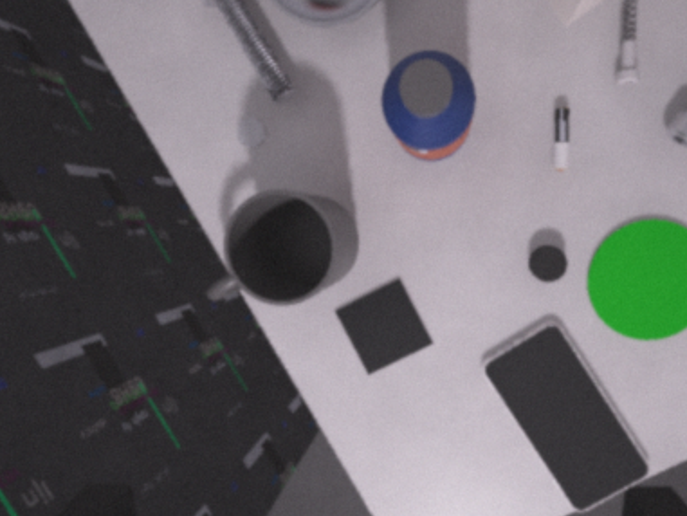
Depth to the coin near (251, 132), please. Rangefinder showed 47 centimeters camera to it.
47 centimeters

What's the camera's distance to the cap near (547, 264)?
~42.3 centimeters

